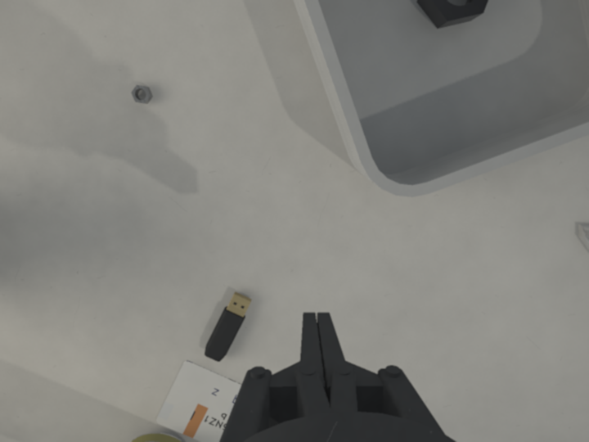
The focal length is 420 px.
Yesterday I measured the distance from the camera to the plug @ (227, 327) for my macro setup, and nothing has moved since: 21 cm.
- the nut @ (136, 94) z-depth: 19 cm
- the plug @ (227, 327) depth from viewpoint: 21 cm
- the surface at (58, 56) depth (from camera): 19 cm
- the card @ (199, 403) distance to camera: 23 cm
